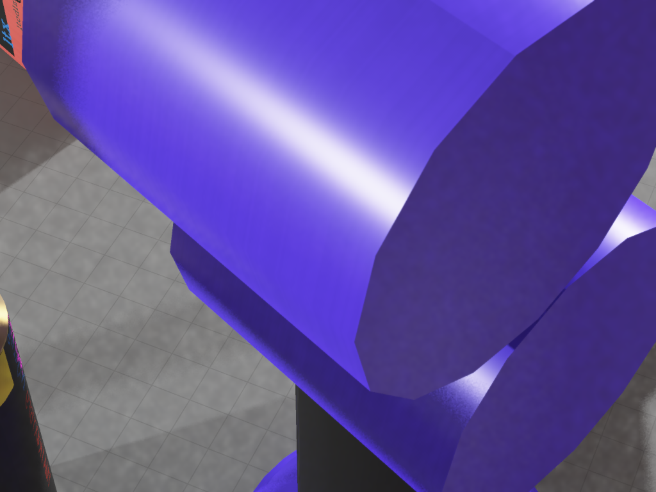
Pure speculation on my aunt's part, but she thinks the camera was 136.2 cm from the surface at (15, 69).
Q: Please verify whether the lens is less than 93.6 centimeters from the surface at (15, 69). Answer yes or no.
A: Yes.
